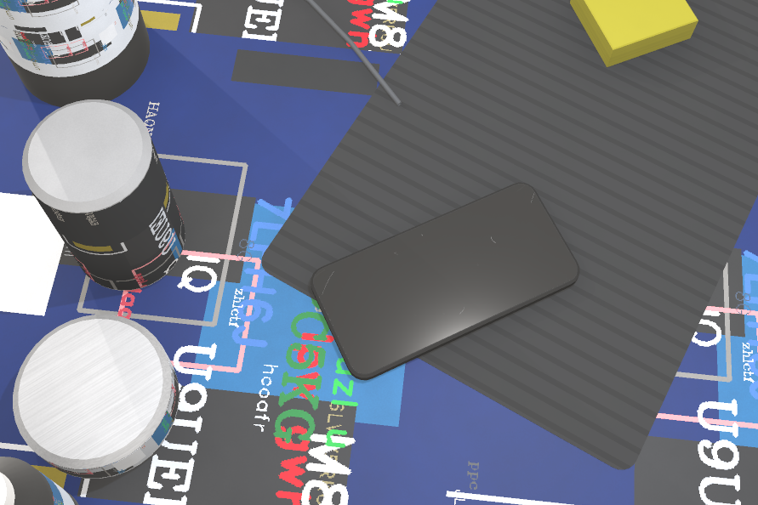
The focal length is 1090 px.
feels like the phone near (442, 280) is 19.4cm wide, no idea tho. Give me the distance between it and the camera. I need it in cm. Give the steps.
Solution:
True size ≈ 7.4 cm
Edges: (420, 224), (470, 332)
Size in pixels = sqrt((470 - 420)^2 + (332 - 224)^2) = 119 px
Distance from the camera = focal length * true size / size in pixels = 1090 * 7.4 / 119 = 67.8 cm
